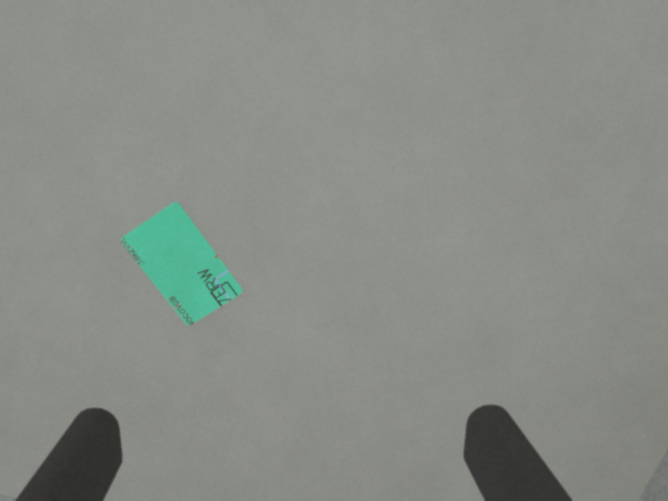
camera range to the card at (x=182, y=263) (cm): 36.9
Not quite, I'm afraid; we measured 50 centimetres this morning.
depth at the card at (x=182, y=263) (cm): 50
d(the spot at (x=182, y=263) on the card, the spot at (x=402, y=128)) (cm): 25.9
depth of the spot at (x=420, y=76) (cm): 47.1
